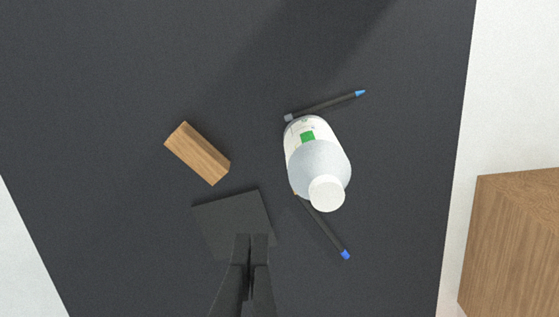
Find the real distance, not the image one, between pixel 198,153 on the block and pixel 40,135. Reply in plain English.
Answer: I get 197 mm.
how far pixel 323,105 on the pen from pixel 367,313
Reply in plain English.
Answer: Around 365 mm, point to point.
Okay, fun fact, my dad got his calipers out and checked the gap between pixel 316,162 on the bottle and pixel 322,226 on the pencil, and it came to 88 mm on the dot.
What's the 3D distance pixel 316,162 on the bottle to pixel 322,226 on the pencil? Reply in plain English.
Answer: I'll go with the given 88 mm.
